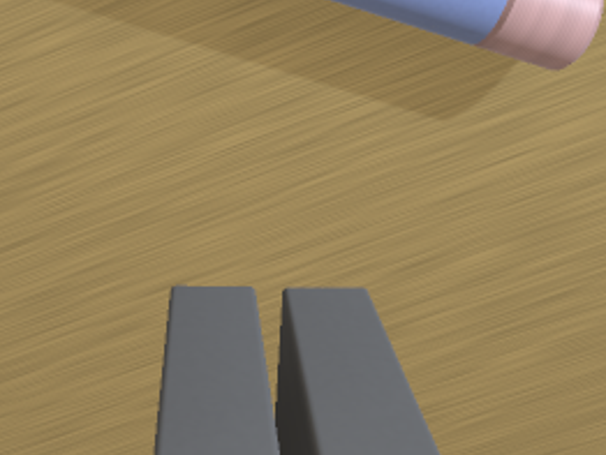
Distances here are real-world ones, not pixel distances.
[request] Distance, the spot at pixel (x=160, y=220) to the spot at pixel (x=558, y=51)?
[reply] 2.5 in
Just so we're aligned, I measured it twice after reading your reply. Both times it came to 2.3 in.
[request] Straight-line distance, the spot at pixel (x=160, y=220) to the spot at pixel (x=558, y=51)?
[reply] 2.3 in
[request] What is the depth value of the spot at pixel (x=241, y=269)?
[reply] 6.3 in
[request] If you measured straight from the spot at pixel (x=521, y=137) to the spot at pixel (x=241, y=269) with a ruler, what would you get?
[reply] 1.7 in
